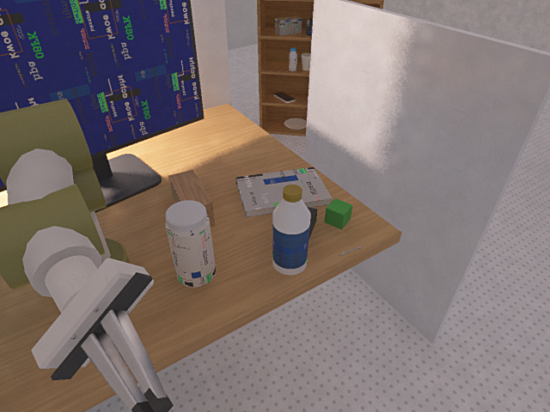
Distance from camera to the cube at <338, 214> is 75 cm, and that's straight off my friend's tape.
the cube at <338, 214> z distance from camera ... 75 cm
